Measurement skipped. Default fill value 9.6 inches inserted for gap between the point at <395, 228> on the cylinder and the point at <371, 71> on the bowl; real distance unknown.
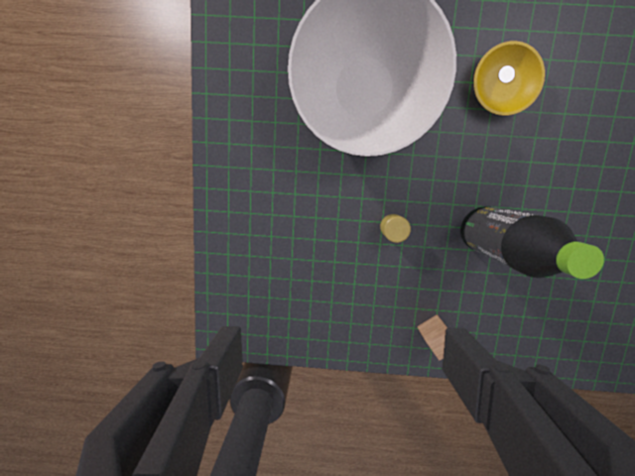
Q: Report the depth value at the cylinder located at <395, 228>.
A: ~16.2 inches
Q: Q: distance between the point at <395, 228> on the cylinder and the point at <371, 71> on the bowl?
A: ~8.2 inches
